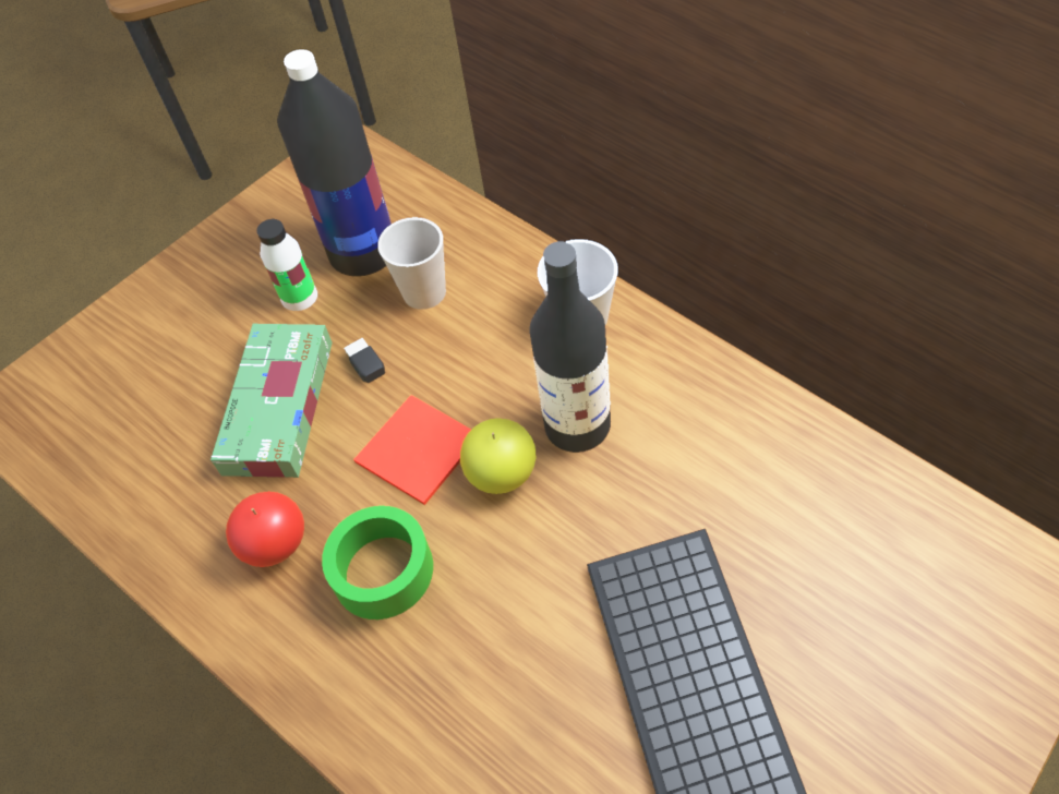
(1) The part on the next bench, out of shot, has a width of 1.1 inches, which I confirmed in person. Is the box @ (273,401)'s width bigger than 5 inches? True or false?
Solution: False
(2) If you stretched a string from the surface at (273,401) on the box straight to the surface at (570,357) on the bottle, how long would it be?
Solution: 15 inches
